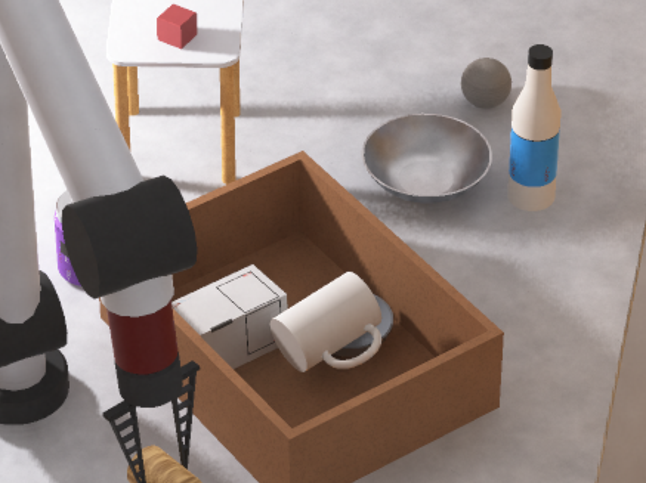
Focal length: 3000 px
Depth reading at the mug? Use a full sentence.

Measured from the camera, the mug is 11.4 ft away.

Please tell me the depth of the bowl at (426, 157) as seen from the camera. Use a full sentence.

In camera coordinates, the bowl at (426, 157) has a depth of 12.7 ft.

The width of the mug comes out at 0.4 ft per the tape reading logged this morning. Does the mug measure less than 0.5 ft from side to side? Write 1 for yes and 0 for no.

1

